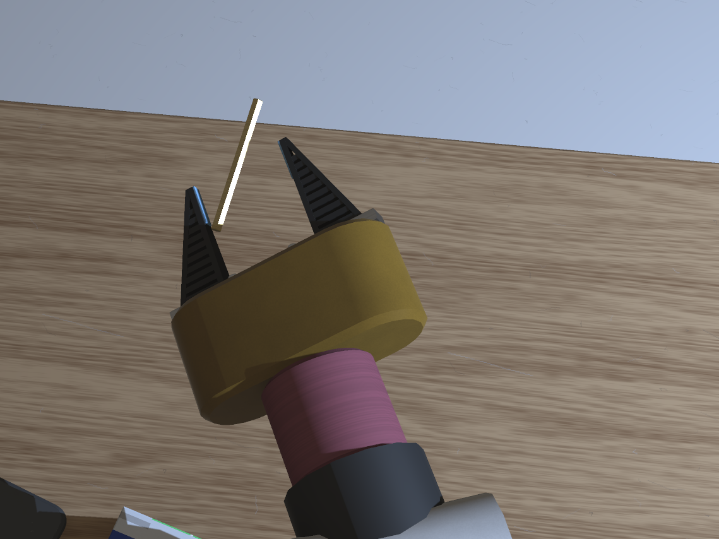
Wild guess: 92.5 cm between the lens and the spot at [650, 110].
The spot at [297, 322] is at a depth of 64 cm.
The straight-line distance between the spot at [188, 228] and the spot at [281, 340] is 9.8 cm.
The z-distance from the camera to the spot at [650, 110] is 165.9 cm.
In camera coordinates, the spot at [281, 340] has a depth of 64 cm.
